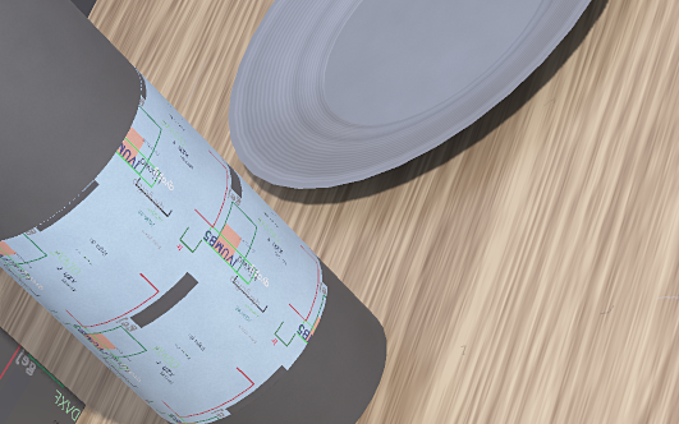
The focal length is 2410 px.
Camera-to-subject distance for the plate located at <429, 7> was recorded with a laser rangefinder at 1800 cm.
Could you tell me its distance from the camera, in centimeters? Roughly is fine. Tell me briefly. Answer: About 109 cm, going by the photo. Is 1800 cm a typo?
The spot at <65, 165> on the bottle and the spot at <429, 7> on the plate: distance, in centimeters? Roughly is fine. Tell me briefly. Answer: Somewhere around 29 cm.
